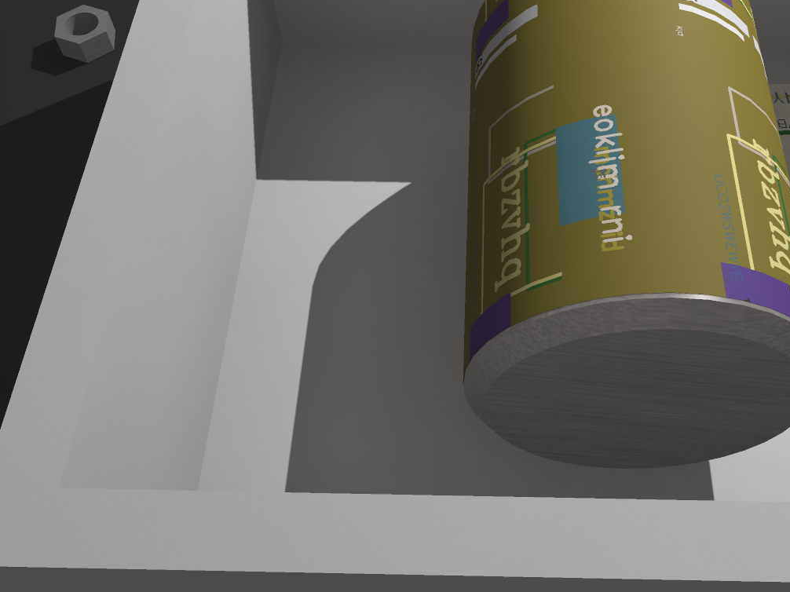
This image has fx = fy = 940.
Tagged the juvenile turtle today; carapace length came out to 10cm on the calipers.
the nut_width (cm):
2
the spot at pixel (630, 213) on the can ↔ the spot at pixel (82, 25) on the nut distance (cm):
22
